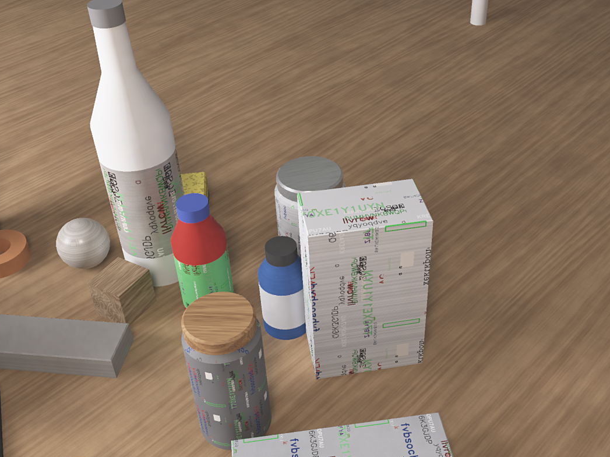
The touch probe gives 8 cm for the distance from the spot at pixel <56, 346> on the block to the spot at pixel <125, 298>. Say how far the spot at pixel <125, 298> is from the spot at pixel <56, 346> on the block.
8 cm

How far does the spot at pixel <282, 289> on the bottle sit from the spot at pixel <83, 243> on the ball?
25 cm

